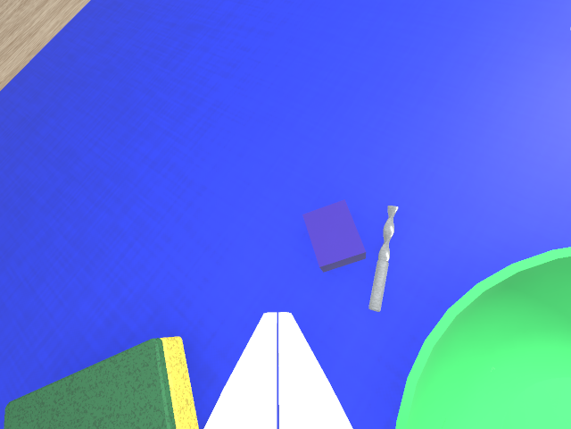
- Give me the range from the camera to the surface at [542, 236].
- 5.5 inches.
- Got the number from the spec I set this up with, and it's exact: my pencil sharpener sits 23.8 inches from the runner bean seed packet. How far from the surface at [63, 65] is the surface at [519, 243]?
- 17.5 inches.
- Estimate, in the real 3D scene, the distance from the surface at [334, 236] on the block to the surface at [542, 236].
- 4.1 inches.
